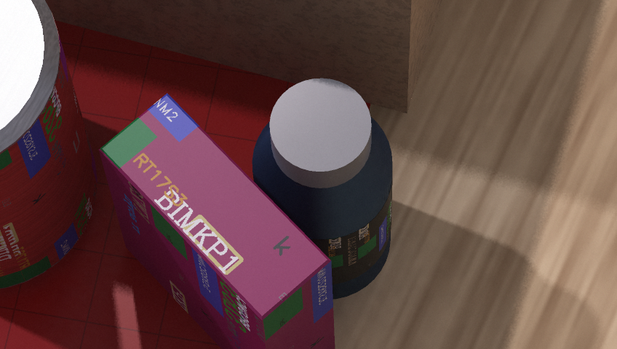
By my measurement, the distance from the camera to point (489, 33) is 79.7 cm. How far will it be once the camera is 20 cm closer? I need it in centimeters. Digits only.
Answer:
59.7
